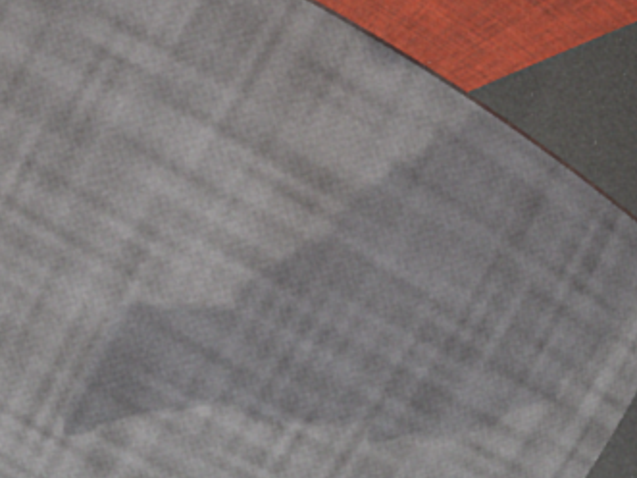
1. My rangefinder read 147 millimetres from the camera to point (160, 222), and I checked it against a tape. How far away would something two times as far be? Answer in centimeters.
29.4 cm
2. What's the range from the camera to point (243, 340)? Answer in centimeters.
15.2 cm
